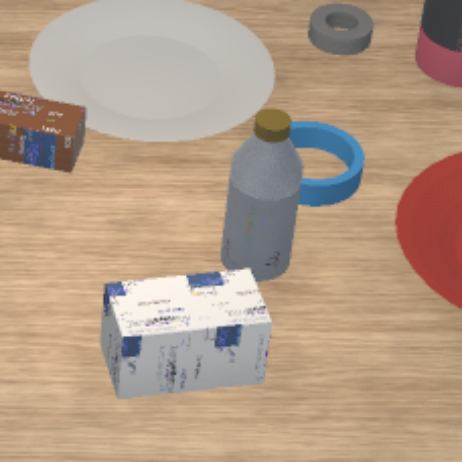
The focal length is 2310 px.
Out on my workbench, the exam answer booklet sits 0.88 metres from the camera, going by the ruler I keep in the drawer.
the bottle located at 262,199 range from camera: 1.94 metres.
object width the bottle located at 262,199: 0.06 metres.
